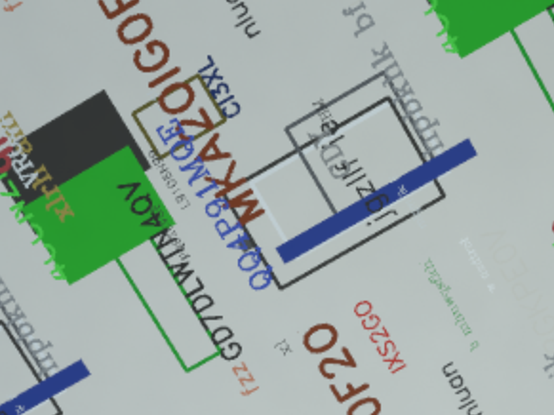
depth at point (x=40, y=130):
8 in
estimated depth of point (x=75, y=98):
8 in
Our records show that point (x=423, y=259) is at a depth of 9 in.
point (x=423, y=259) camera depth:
9 in
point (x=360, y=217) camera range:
9 in
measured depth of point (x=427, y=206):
9 in
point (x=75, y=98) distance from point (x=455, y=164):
4 in
